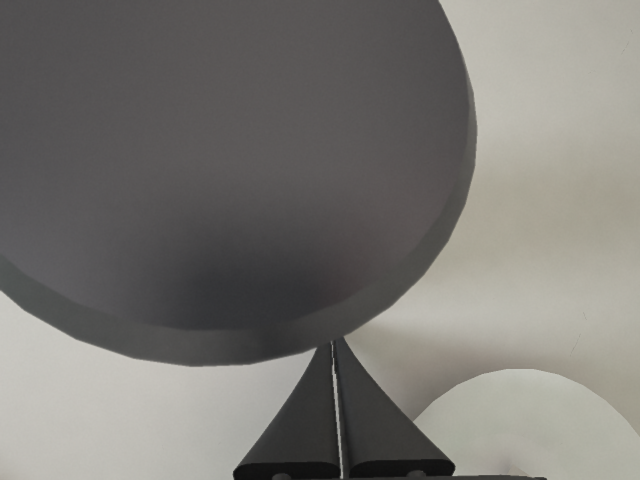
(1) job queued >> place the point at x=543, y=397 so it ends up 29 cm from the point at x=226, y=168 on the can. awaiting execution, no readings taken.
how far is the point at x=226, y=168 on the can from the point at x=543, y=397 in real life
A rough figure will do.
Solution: 18 cm.
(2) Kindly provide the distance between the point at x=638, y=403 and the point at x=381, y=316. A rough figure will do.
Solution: 15 cm.
